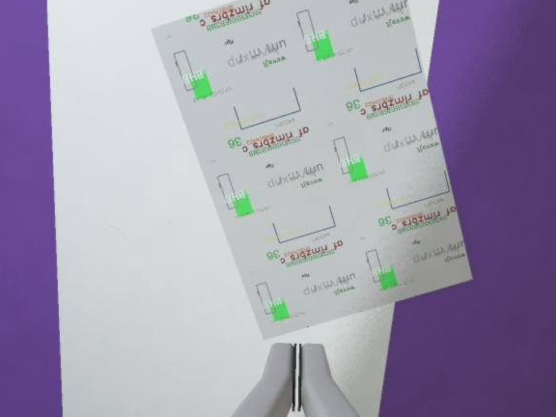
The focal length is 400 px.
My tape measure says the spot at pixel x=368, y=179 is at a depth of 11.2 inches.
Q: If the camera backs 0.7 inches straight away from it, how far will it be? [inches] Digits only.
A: 11.9
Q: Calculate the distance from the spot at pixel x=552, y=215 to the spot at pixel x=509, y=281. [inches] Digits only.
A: 2.3
